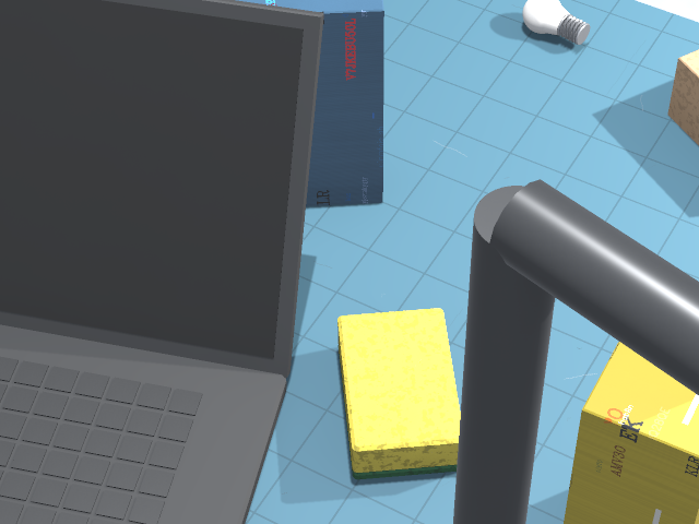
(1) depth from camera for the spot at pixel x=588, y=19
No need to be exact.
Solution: 48 in, roughly.
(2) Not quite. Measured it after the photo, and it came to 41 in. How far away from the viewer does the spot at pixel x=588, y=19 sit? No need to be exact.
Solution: The camera is 41 in from the spot at pixel x=588, y=19.
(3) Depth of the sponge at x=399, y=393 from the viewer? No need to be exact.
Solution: 32 in from the camera.
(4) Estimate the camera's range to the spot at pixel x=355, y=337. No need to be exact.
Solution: The camera is 33 in from the spot at pixel x=355, y=337.
